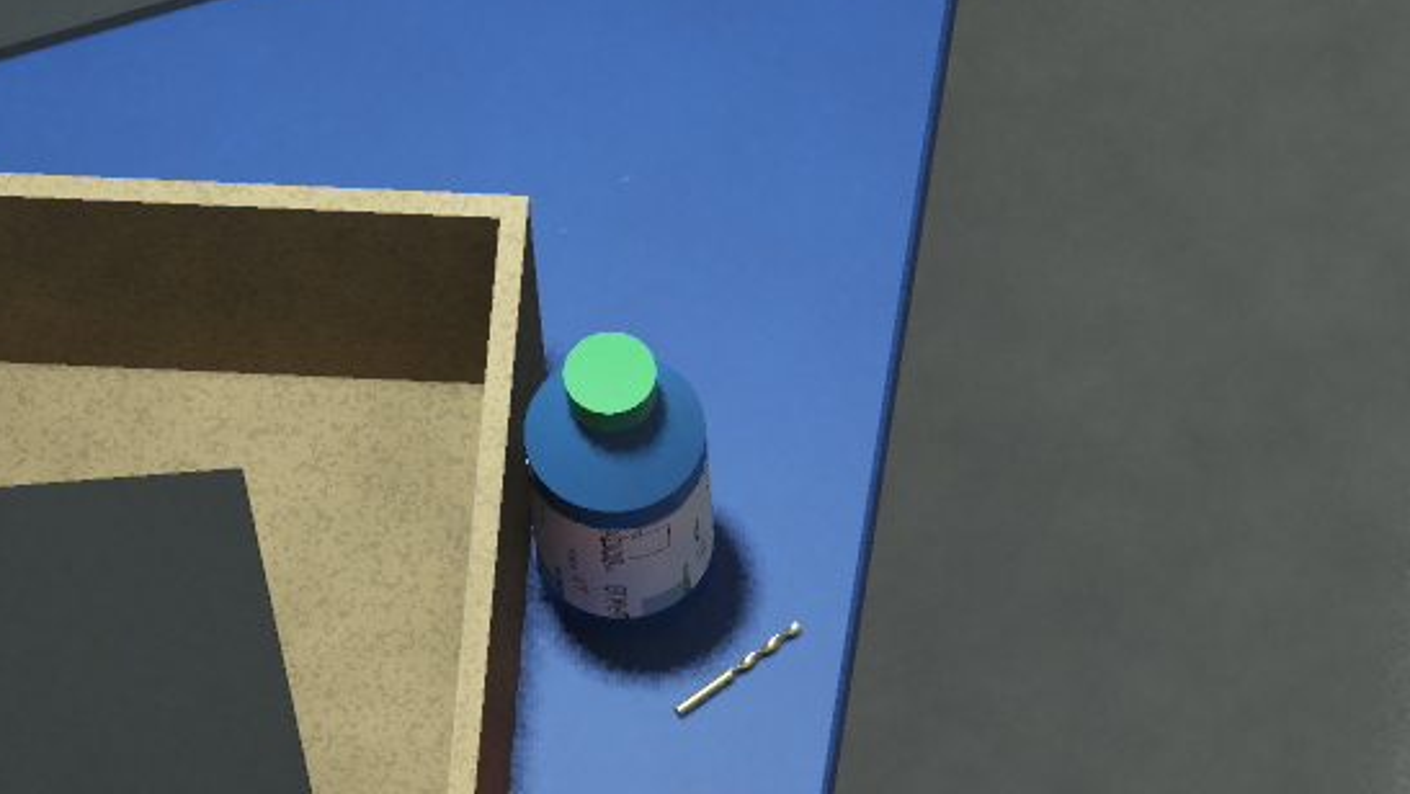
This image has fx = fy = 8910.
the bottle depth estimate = 2.91 m.
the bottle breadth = 0.06 m.
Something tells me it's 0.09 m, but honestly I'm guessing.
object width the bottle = 0.06 m.
